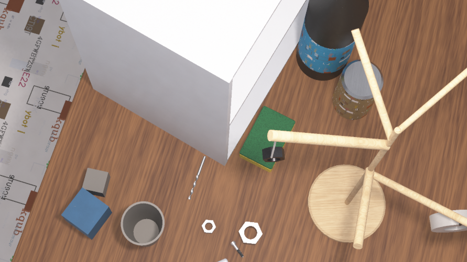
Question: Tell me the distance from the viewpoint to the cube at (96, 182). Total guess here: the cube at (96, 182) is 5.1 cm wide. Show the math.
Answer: True size ≈ 3.8 cm
Endpoints: (84, 179), (108, 185)
Size in the image = √((108 − 84)² + (185 − 179)²) = 25 px
Focal length ≈ 920 px
Distance = focal length × true size ÷ size in the image = 920 × 3.8 ÷ 25 = 139.8 cm
